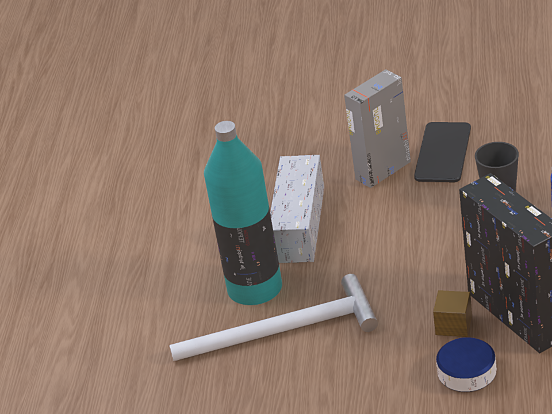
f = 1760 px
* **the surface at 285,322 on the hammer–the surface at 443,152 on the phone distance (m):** 0.49
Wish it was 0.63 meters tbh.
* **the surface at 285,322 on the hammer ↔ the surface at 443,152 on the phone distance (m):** 0.49
